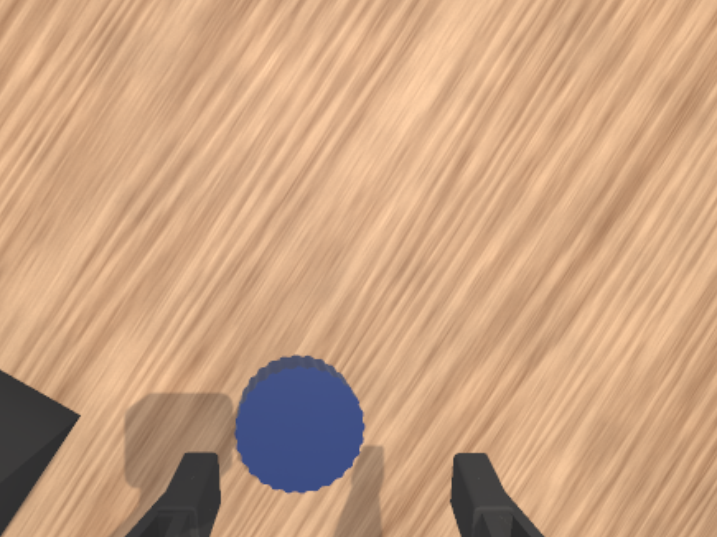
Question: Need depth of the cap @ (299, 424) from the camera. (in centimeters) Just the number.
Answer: 23.6

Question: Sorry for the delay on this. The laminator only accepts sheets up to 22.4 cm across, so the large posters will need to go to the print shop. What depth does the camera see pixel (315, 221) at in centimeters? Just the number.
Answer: 26.5

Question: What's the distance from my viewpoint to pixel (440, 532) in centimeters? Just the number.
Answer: 27.9

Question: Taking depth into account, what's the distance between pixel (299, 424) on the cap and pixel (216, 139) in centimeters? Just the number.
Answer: 13.7

